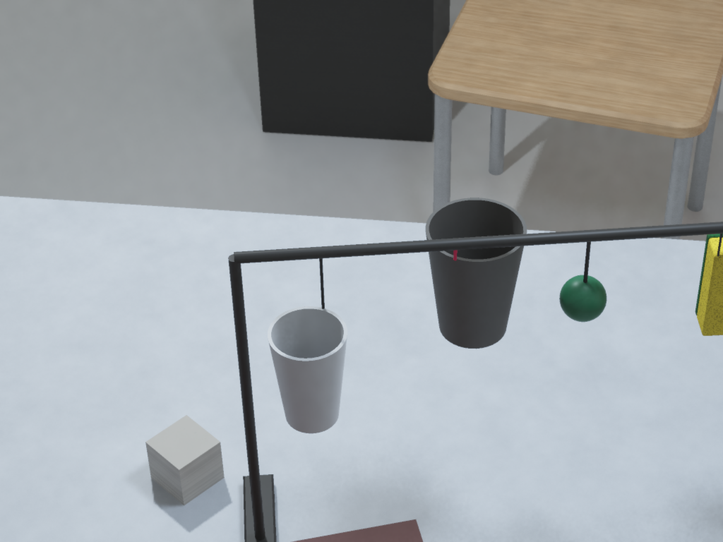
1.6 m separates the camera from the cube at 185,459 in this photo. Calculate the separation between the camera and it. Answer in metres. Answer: 1.6 m.
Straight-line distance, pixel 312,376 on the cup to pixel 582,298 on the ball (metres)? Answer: 0.24 m.
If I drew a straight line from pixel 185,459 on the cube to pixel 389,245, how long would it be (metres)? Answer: 0.38 m.
